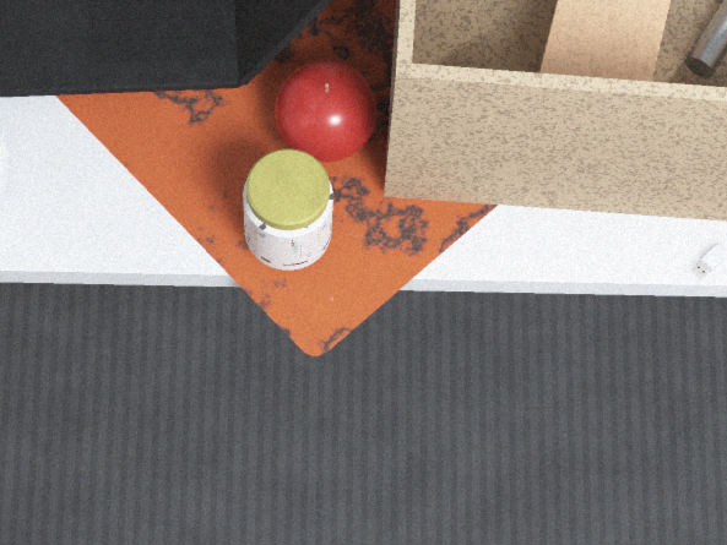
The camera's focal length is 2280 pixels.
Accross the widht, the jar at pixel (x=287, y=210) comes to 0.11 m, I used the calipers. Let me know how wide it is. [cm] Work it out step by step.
Real size = 11.0 cm (given)
There's nothing to calculate: the width is 11.0 cm.
